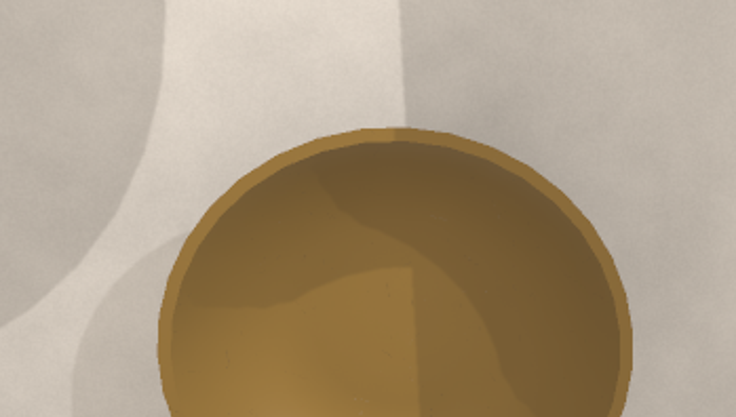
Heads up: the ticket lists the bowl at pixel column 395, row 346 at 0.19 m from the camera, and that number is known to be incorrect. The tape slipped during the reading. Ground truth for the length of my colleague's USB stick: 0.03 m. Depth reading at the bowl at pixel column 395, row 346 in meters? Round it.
About 0.22 m.

